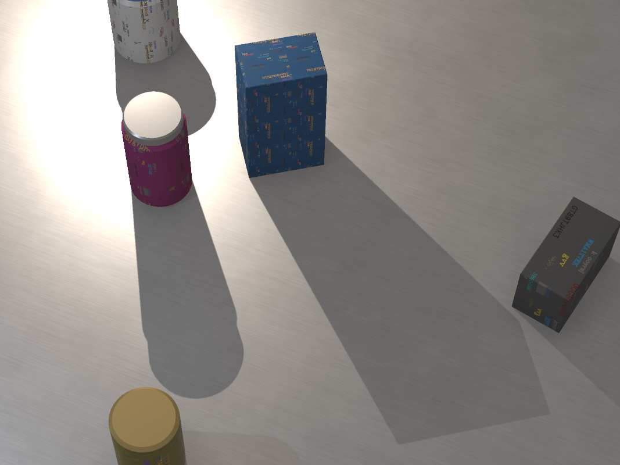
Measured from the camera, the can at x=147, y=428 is 1.54m away.
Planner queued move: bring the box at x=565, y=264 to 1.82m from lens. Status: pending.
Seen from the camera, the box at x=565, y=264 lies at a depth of 1.69m.
